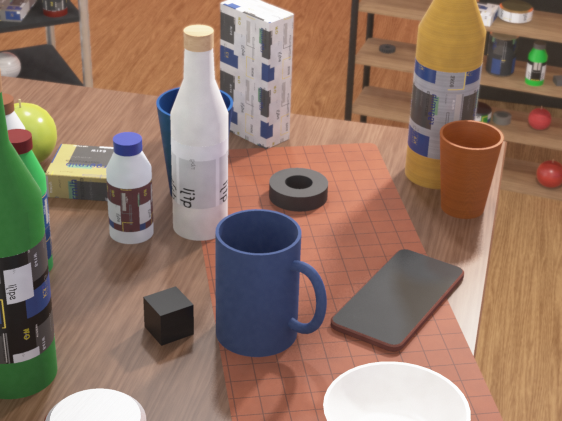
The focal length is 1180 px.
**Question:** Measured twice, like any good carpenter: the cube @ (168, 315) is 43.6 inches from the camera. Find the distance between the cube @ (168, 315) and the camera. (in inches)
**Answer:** That's given as 43.6 inches.

